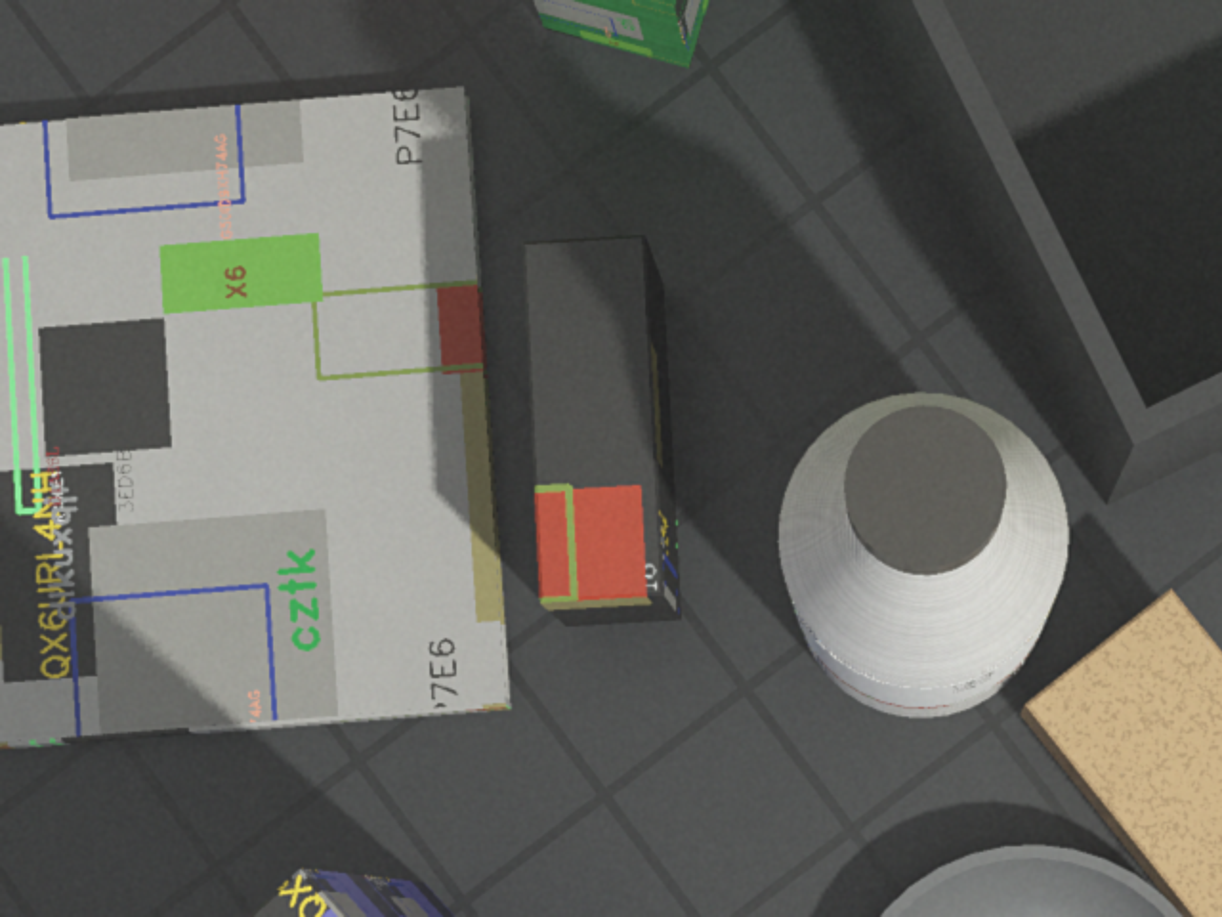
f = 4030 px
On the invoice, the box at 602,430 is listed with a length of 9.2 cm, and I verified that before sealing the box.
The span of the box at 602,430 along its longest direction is 9.2 cm.
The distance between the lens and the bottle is 74.1 cm.
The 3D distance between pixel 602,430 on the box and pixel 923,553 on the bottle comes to 18 cm.
